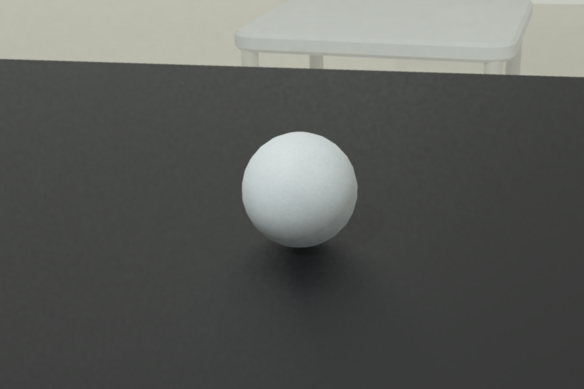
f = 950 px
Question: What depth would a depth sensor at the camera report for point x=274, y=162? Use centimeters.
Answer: 33.7 centimeters

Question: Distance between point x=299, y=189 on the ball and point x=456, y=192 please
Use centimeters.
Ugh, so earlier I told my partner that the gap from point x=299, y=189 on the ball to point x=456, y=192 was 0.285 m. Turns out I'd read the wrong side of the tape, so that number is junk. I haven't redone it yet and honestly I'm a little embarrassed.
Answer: 10.1 centimeters

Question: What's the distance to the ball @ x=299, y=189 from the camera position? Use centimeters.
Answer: 33.2 centimeters

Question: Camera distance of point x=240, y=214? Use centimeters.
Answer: 38.9 centimeters

